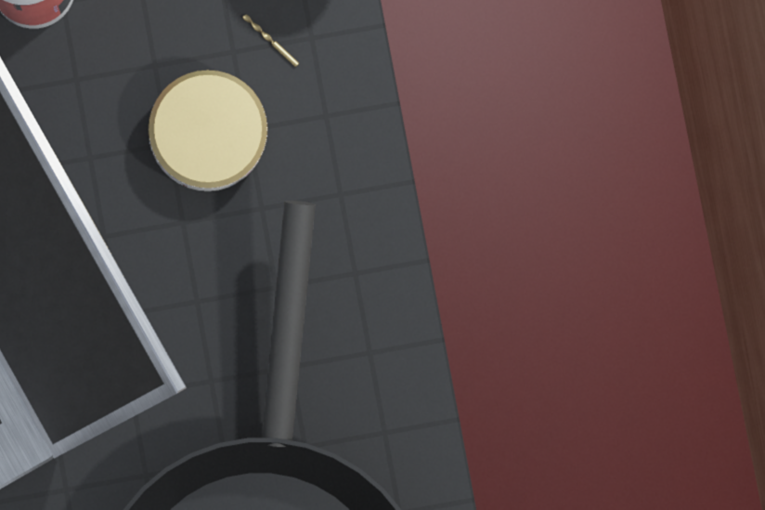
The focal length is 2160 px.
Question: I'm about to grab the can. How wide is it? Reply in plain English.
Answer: It measures about 0.08 m.

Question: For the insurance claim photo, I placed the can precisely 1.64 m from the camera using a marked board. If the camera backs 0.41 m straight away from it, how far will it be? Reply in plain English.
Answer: That comes to 2.05 m.

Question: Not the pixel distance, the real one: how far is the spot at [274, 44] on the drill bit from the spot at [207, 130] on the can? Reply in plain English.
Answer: It comes to 0.09 m.

